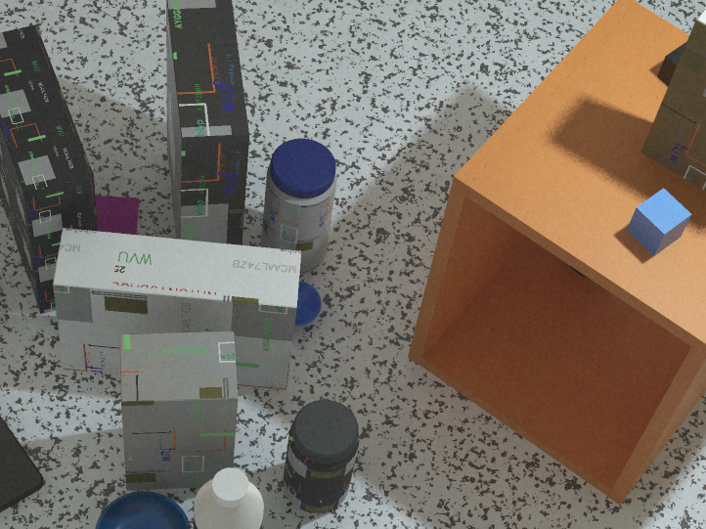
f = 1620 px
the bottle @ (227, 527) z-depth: 1.34 meters
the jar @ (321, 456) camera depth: 1.38 meters
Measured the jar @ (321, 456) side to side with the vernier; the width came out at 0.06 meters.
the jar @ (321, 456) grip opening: 0.06 meters
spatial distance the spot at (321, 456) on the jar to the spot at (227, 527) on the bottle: 0.1 meters
